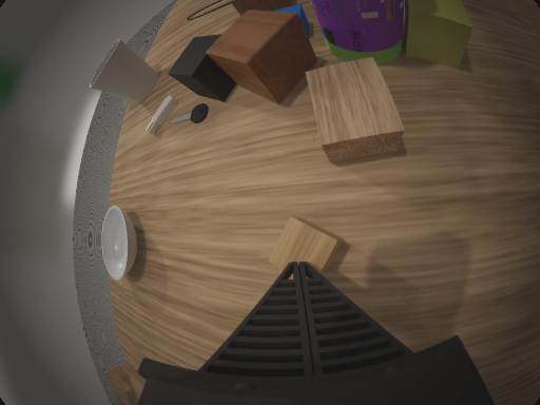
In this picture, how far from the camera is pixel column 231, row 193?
15.5 cm
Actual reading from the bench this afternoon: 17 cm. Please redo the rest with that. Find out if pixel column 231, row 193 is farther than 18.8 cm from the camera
nope
